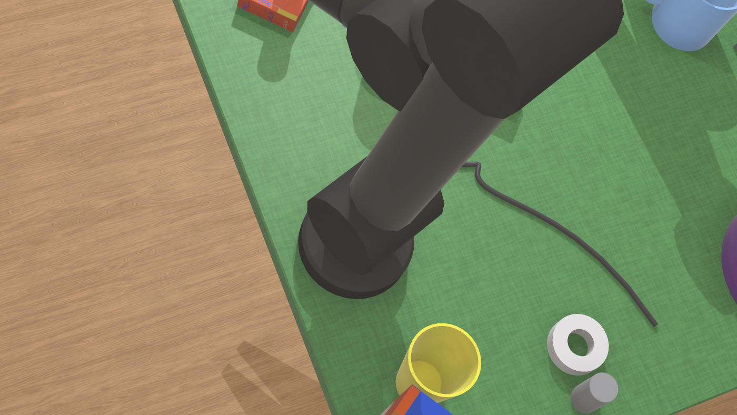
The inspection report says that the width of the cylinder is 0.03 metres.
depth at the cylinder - 1.19 metres
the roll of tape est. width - 0.06 metres
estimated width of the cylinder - 0.03 metres
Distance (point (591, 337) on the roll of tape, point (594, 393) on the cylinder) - 0.08 metres
